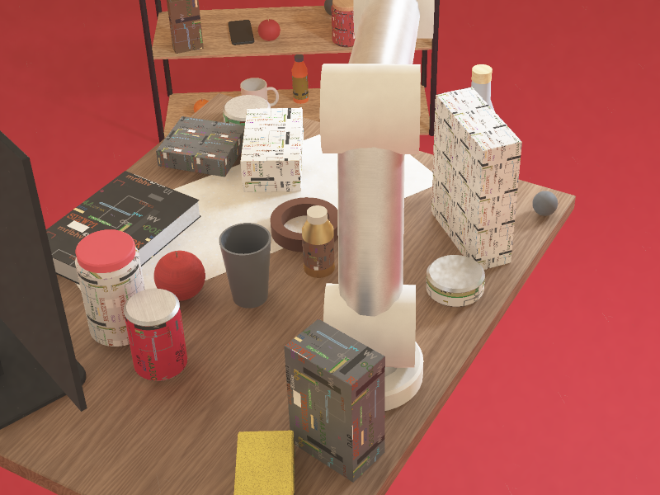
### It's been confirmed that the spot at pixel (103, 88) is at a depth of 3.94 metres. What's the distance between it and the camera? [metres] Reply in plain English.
The spot at pixel (103, 88) has a depth from the camera of 3.94 metres.

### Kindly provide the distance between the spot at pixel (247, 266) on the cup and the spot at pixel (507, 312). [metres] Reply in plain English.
Taking depth into account, the spot at pixel (247, 266) on the cup and the spot at pixel (507, 312) are 1.51 metres apart.

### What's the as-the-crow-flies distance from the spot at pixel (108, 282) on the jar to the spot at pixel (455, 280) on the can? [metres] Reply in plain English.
The vector from the spot at pixel (108, 282) on the jar to the spot at pixel (455, 280) on the can has a length of 0.49 metres.

